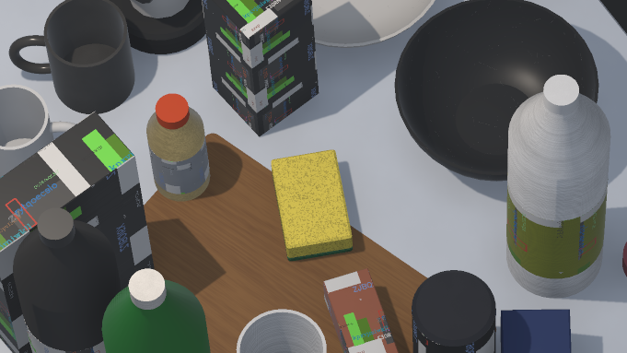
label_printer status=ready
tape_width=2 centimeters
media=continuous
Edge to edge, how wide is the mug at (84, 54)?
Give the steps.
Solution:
Depth ≈ 346.6 cm
Opposite edges: (48, 18), (127, 97)
Span in the image = sqrt((127 - 48)^2 + (97 - 18)^2) = 112 px
Focal length ≈ 3720 px
True span = depth * span in the image / focal length = 346.6 * 112 / 3720 = 10.4 cm
